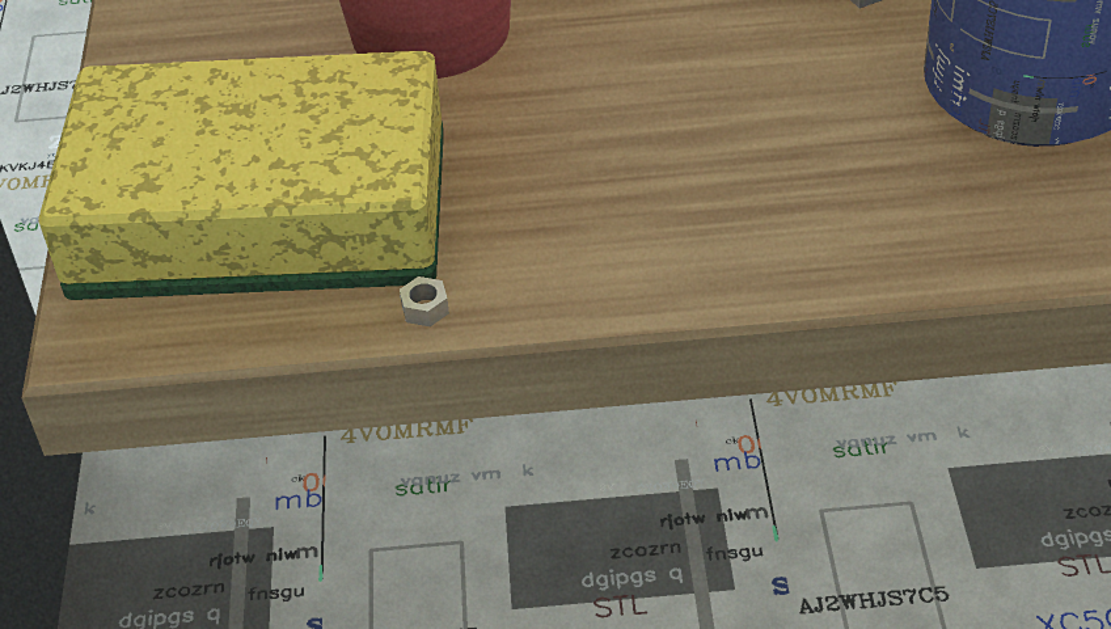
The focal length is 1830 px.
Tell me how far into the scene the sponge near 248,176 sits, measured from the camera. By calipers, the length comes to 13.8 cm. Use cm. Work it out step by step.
True size ≈ 13.8 cm, as given
Edges: (47, 184), (440, 167)
Size in the image = √((440 - 47)² + (184 - 167)²) = 393 px
Depth = focal length × true size / size in the image = 1830 × 13.8 / 393 = 64.3 cm
